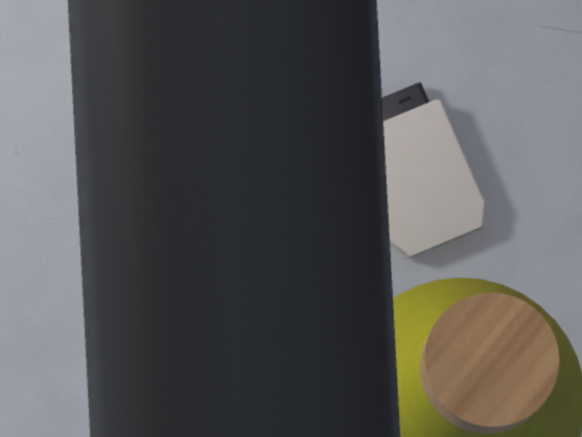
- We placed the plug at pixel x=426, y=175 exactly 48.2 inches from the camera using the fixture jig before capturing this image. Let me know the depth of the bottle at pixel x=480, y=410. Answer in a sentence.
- It's 39.1 inches away.
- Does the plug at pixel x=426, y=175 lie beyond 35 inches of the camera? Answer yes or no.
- Yes.
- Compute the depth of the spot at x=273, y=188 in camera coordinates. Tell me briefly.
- Depth: 23.9 inches.
